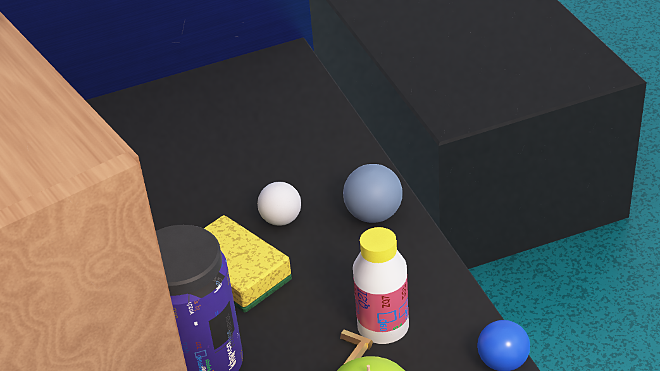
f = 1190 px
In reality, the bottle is 4.4 cm wide.
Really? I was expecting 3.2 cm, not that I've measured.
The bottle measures 4.4 cm across.
